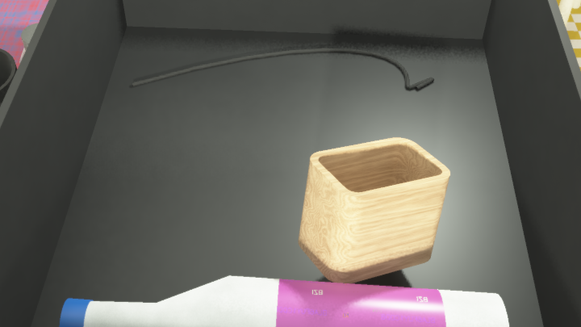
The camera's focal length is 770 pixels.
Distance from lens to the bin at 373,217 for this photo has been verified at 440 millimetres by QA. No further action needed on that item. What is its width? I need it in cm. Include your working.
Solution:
Distance: about 44.0 cm (given)
Opposite edges: (304, 201), (438, 220)
Span in pixels = sqrt((438 - 304)^2 + (220 - 201)^2) = 135 px
Actual span = distance * span in pixels / focal length = 44.0 * 135 / 770 = 7.7 cm
